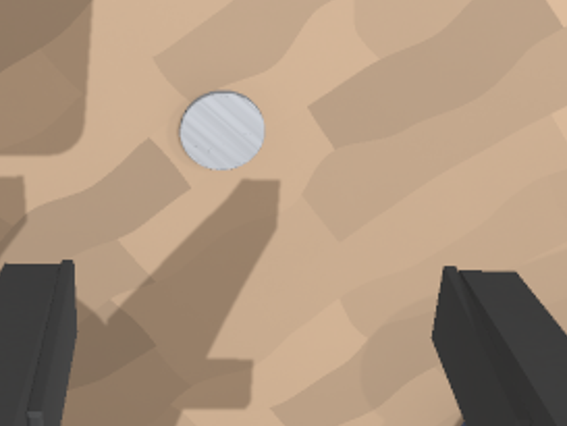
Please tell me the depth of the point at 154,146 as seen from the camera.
That's 19.1 centimeters.
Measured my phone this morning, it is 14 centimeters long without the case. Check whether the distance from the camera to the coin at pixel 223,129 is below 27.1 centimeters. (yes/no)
yes
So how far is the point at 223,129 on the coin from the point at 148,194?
The distance is about 2.3 centimeters.
